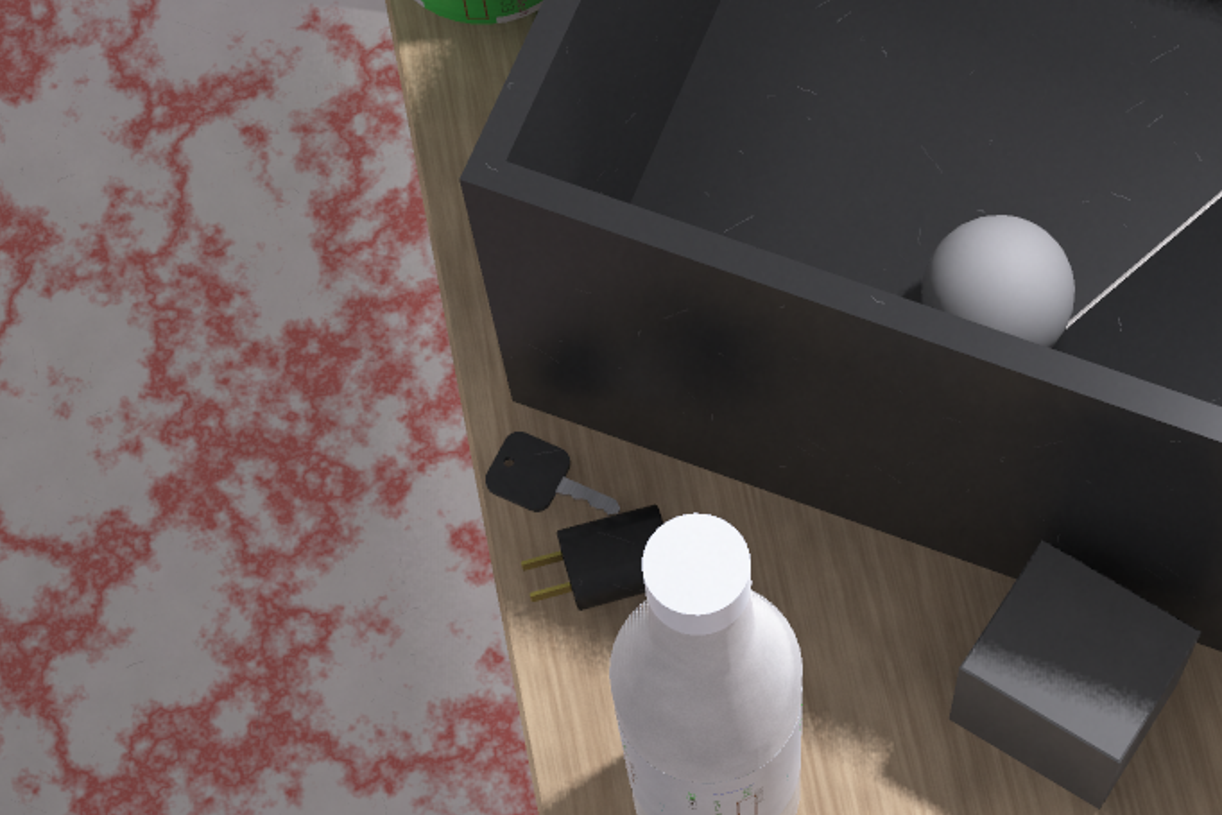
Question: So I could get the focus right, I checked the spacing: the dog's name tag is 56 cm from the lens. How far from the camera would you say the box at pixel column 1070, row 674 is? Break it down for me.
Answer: Physical span ≈ 6.5 cm
Edge pixels: (988, 623), (1152, 722)
Apparent span = √((1152 − 988)² + (722 − 623)²) = 192 px
Focal length ≈ 2620 px
Depth = focal length × physical span ÷ apparent span = 2620 × 6.5 ÷ 192 = 88.7 cm
